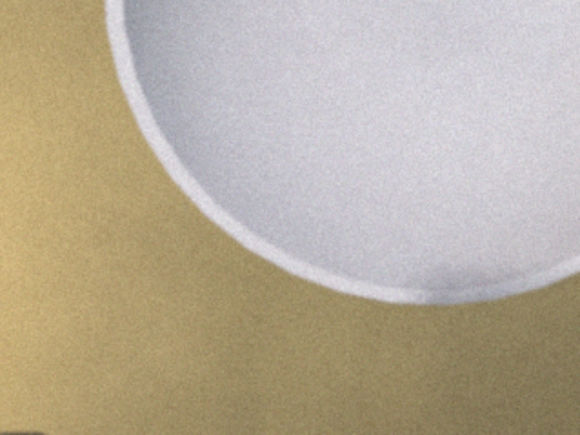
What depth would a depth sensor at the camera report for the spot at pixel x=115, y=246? ~27.6 centimetres.
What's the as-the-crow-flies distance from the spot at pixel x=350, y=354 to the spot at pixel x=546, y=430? ~5.3 centimetres.
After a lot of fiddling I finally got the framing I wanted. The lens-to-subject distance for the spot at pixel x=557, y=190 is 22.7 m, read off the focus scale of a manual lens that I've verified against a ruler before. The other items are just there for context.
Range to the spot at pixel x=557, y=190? About 22.7 centimetres, going by the photo. Is 22.7 m a typo?
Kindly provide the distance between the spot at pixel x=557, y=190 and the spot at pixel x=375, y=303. ~6.3 centimetres.
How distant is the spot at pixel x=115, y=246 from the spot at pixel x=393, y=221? ~7.5 centimetres.
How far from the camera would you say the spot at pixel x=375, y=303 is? ~27.3 centimetres.
